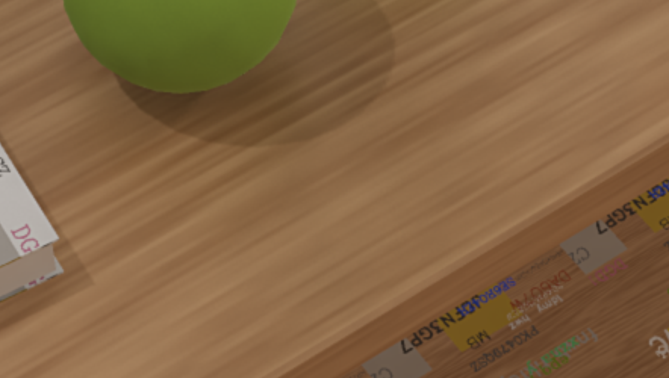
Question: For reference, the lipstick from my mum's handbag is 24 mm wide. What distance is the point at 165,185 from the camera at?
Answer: roughly 778 mm

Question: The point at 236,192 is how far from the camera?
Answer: roughly 777 mm

